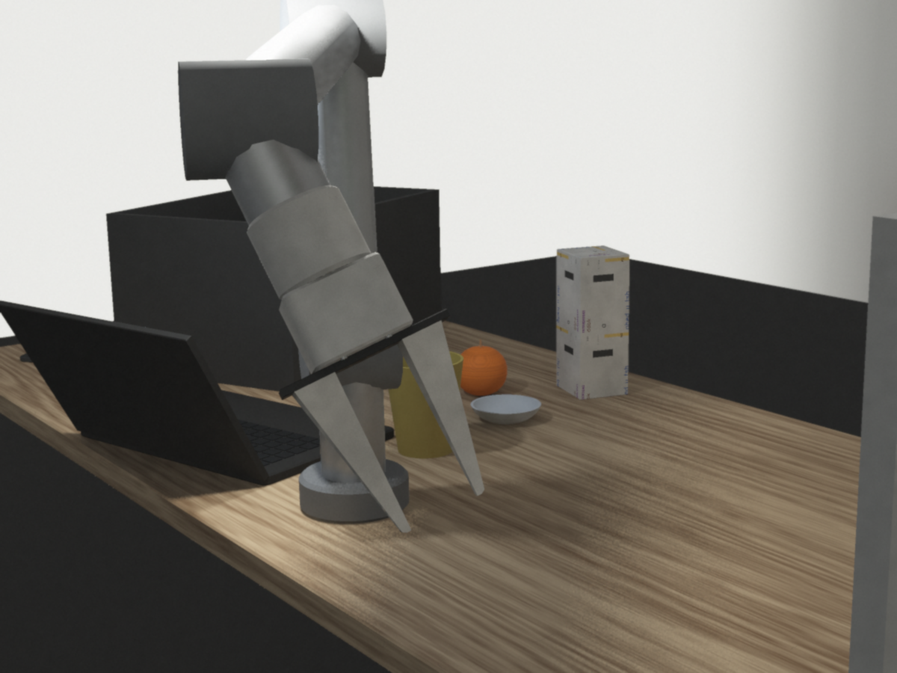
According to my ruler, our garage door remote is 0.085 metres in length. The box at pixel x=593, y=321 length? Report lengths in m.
0.19
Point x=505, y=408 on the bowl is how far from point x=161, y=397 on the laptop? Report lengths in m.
0.44
